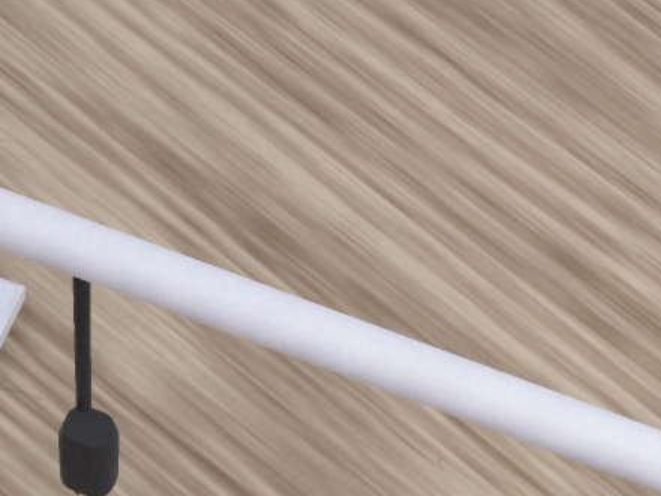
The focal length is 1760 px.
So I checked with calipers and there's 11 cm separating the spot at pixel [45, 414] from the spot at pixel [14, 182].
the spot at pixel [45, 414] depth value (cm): 72.2
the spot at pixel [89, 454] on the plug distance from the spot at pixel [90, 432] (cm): 0.7
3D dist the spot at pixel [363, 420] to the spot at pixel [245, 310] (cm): 29.4
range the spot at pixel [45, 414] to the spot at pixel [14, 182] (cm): 11
